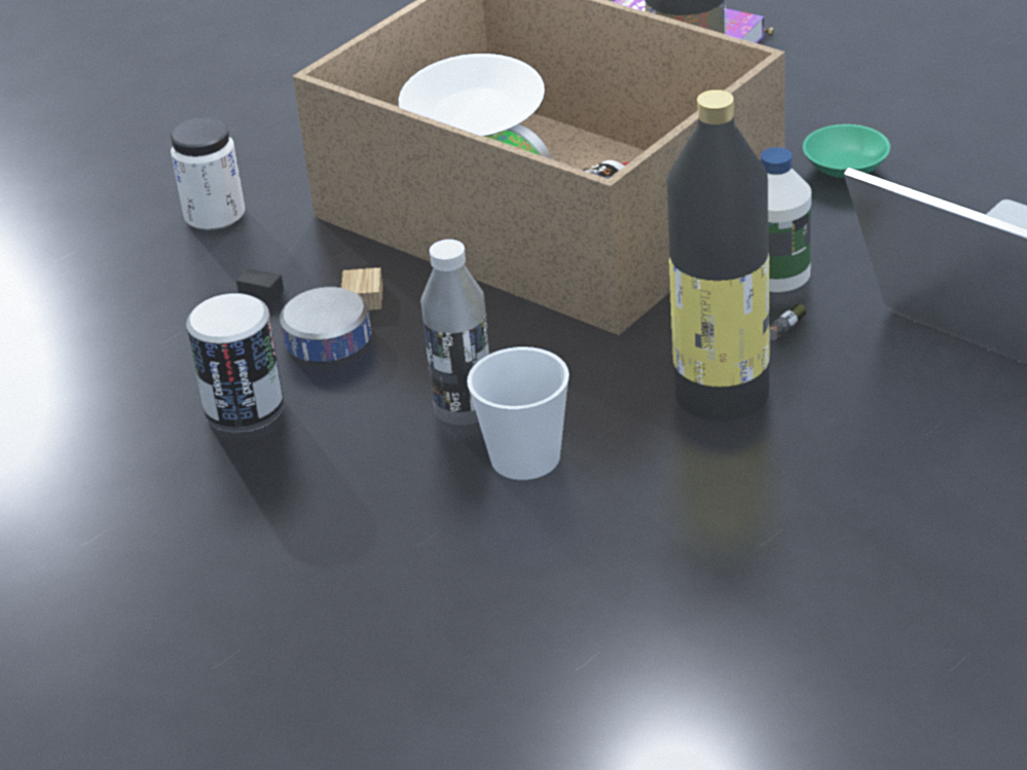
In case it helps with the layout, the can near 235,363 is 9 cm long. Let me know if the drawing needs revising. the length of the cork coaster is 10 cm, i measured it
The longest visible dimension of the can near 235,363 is 9 cm.
